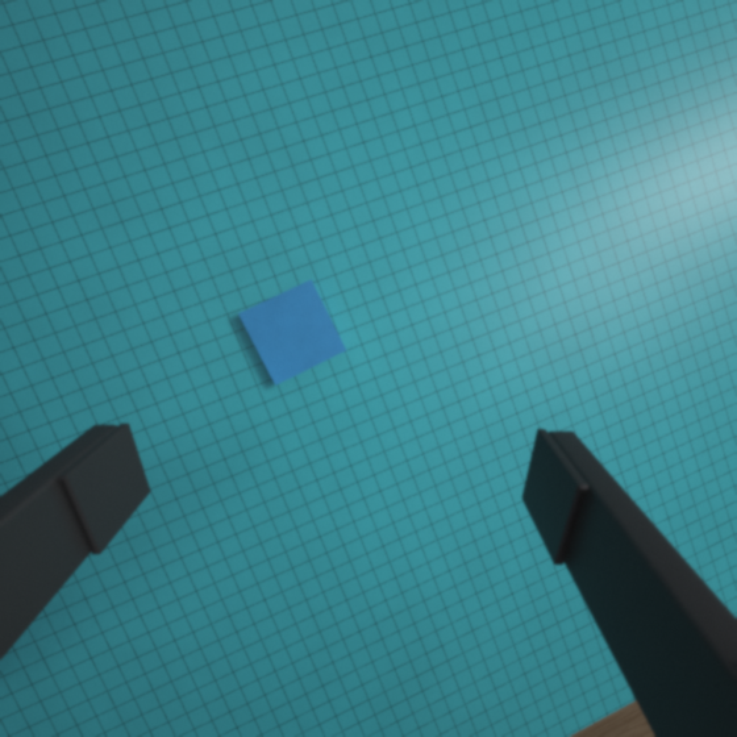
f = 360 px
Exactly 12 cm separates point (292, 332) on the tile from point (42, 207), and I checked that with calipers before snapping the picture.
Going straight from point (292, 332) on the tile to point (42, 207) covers 12 cm.
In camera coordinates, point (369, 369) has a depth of 17.7 cm.
